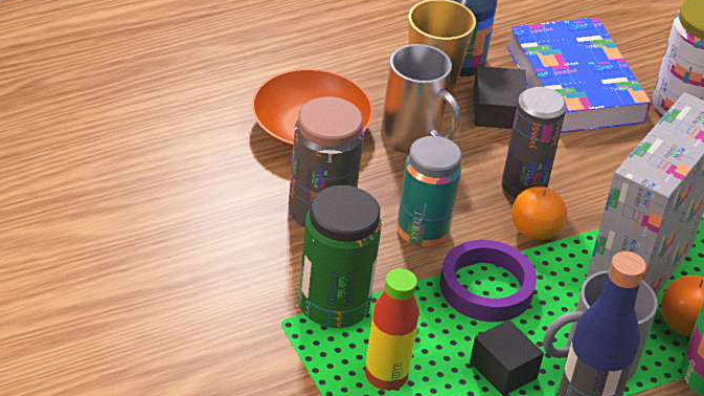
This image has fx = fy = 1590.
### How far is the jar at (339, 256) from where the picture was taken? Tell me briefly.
Maybe 1.62 m.

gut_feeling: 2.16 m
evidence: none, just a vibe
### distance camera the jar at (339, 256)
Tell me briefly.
Close to 1.62 m.

